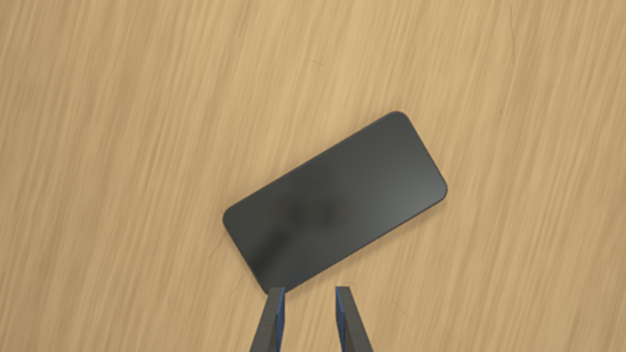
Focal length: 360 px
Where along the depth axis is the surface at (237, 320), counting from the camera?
The depth is 25.1 centimeters.
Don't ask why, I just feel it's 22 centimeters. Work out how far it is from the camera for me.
That's 25.1 centimeters.
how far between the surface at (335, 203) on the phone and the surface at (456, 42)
About 14 centimeters apart.
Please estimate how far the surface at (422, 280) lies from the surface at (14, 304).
Roughly 28.3 centimeters.
